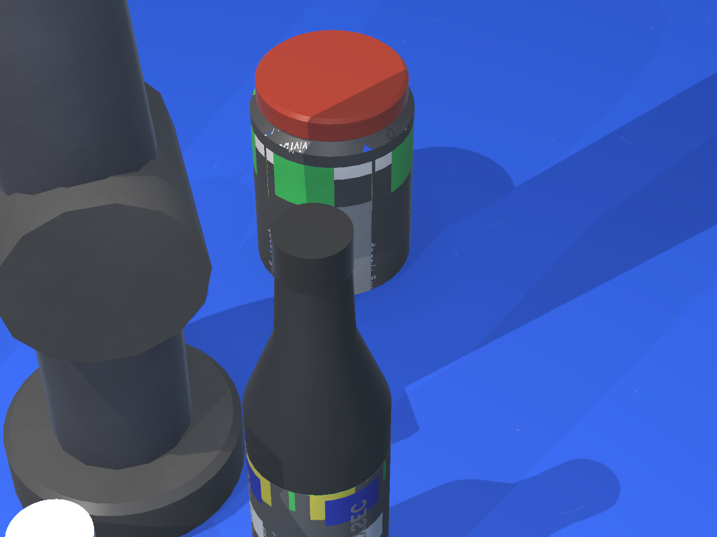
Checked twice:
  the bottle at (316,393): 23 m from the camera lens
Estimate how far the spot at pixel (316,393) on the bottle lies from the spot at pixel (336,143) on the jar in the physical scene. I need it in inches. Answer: 8.7 in
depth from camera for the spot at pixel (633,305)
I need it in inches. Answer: 33.9 in
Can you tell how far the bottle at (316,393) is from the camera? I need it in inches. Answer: 23 m can't be right. It looks like about 23.4 in.
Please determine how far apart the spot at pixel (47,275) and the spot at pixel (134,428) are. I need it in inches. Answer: 4.8 in
